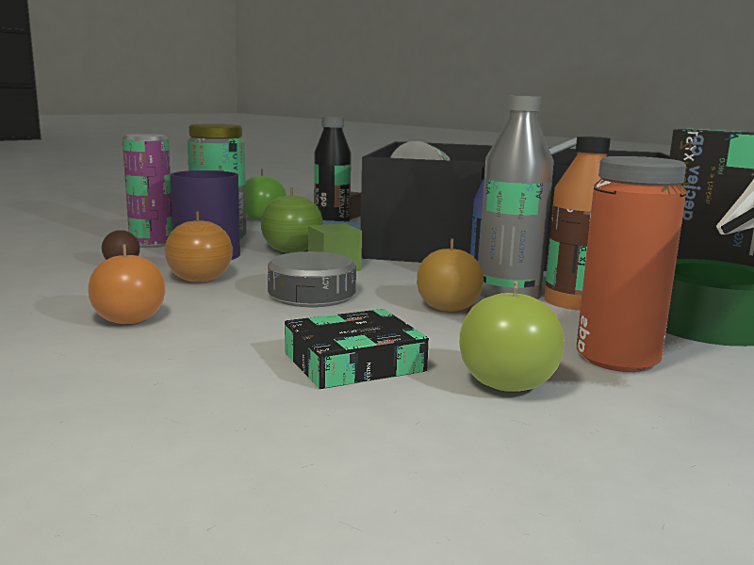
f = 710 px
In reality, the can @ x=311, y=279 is 3.2 inches wide.
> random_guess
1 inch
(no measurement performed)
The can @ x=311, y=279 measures 3.2 inches across.
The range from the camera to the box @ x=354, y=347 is 18.9 inches.
